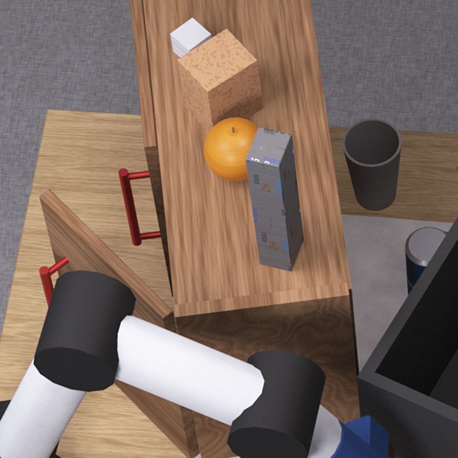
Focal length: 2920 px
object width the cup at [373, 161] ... 0.06 meters
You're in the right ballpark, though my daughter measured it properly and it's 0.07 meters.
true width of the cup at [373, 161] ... 0.07 meters
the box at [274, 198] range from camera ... 3.35 meters
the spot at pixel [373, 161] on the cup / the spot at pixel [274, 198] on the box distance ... 0.6 meters
